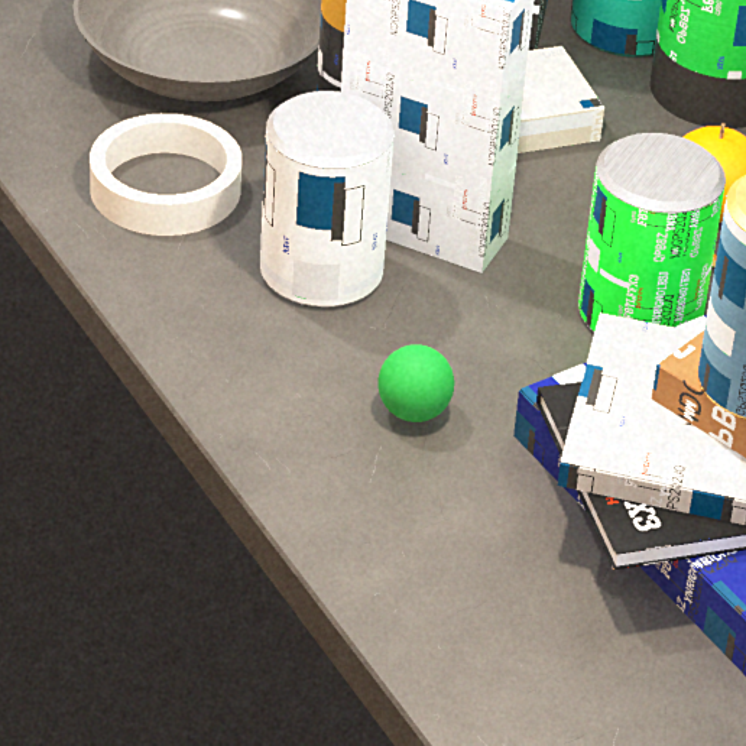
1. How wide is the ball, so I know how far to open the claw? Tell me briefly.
The width of the ball is 0.04 metres.
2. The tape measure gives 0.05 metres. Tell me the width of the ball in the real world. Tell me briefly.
The ball has a width of 0.05 metres.
